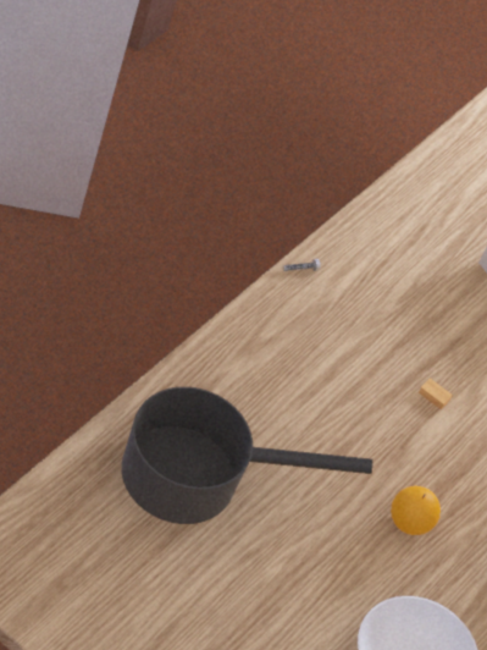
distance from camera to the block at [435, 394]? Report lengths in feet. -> 10.3 feet
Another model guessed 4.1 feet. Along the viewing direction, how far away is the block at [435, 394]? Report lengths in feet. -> 10.3 feet
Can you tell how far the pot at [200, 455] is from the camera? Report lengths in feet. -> 9.7 feet
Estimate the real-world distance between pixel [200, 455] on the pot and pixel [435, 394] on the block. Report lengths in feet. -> 1.3 feet
